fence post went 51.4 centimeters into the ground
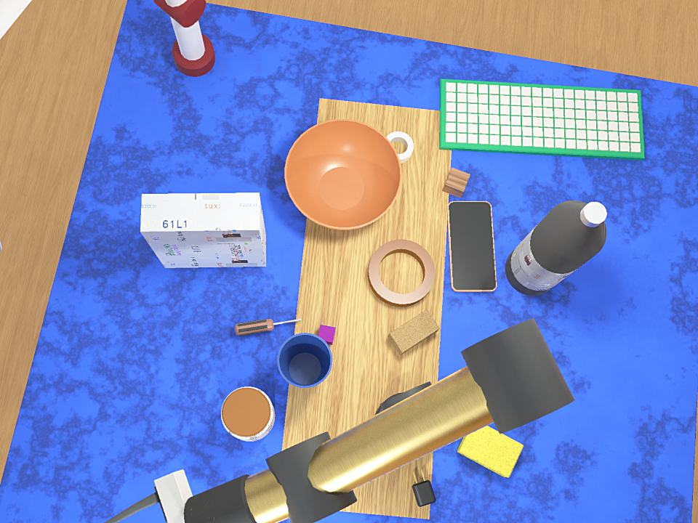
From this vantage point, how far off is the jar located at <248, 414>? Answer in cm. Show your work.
True size: about 7.9 cm
Edges: (229, 395), (267, 433)
Size in pixels = sqrt((267 - 229)^2 + (433 - 395)^2) = 54 px
Focal length: about 810 px
Depth = focal length * true size / size in pixels = 810 * 7.9 / 54 = 118.5 cm
